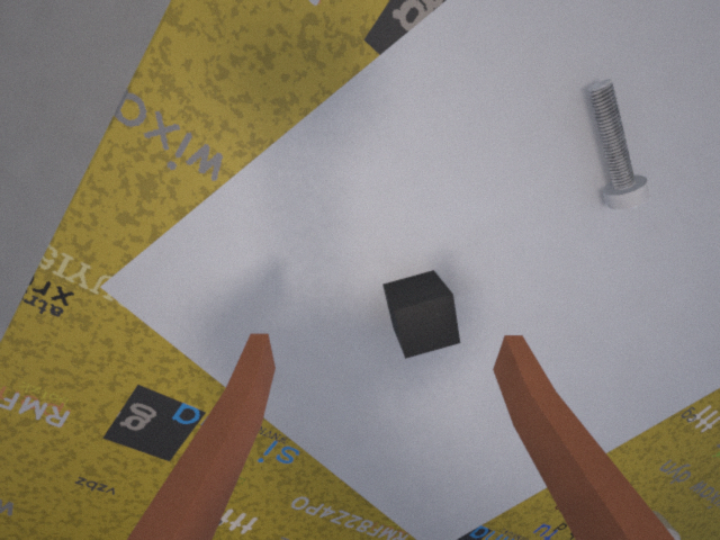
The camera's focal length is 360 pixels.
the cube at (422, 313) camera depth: 21.3 cm
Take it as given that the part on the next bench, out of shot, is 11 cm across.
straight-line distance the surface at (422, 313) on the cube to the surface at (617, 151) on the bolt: 14.9 cm
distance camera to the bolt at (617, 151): 21 cm
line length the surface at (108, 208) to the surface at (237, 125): 8.9 cm
